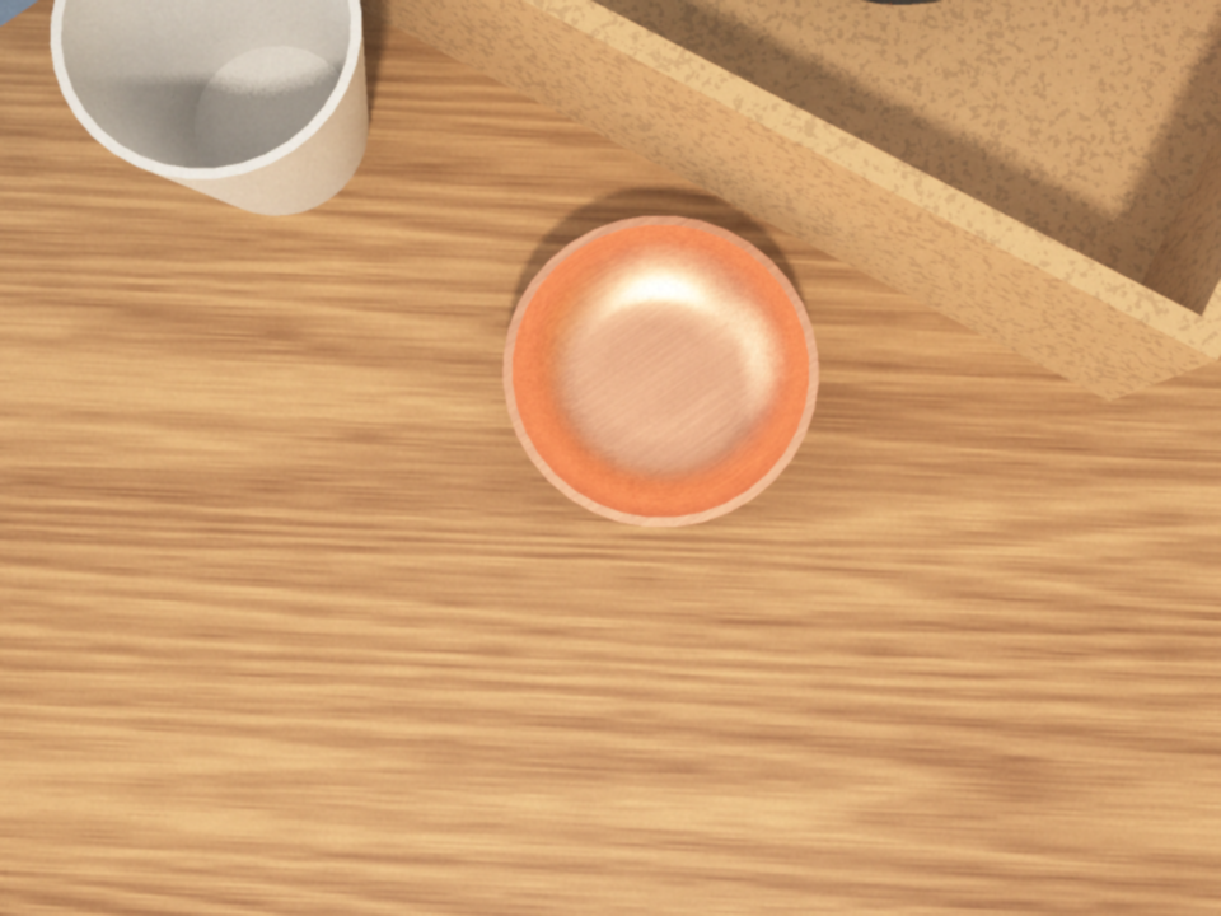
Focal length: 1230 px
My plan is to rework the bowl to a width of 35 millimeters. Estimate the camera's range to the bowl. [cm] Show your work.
True size ≈ 10.0 cm
Edge pixels: (504, 371), (817, 371)
Apparent size = 817 - 504 = 313 px
Distance = focal length · true size / apparent size = 1230 · 10.0 / 313 = 39.3 cm
